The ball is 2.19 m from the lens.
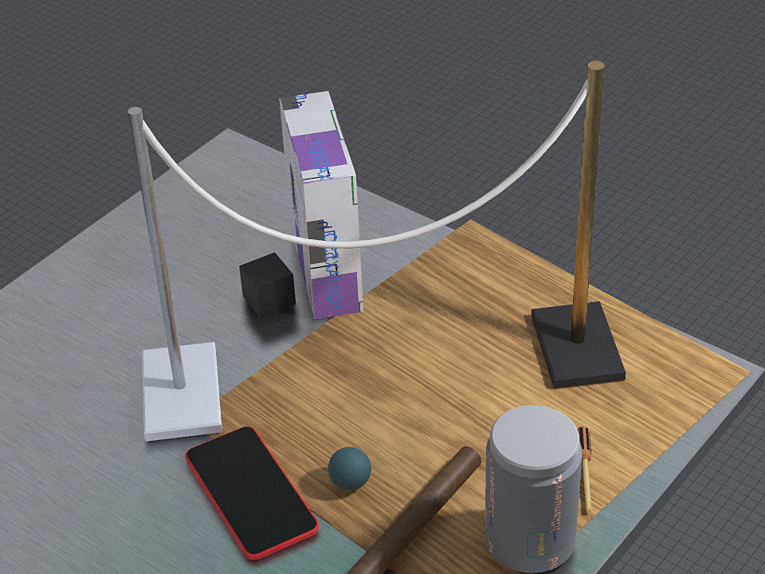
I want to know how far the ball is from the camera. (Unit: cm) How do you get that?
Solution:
Distance from the camera = 219.0 cm (as stated)
Answer: 219.0 cm
